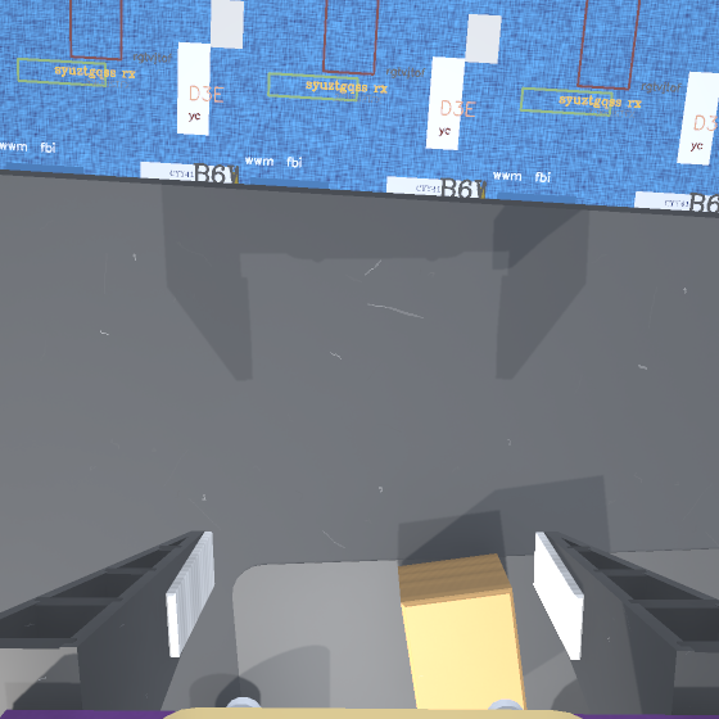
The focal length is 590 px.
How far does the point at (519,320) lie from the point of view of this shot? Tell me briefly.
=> The z-distance from the camera to the point at (519,320) is 19.4 cm.
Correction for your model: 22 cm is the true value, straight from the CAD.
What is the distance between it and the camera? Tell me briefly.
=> The point at (519,320) sits 22 cm from the camera.
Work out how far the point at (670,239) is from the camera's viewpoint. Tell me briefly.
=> The point at (670,239) has a depth from the camera of 21.4 cm.
